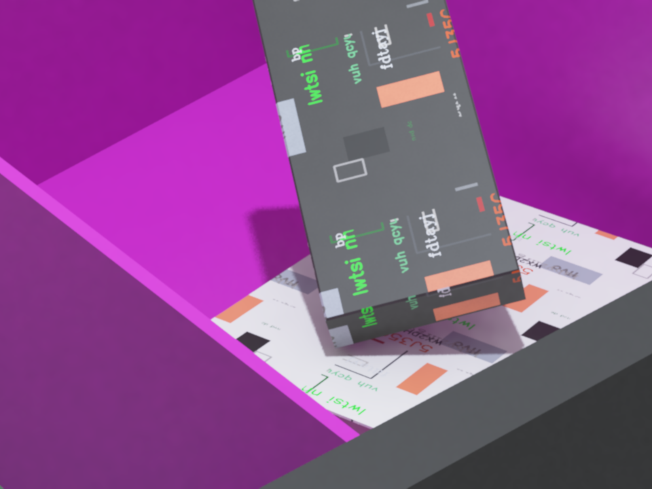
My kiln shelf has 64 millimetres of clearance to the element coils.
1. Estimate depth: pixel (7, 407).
Maybe 1033 millimetres.
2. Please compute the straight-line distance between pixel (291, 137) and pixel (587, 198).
My estimate is 194 millimetres.
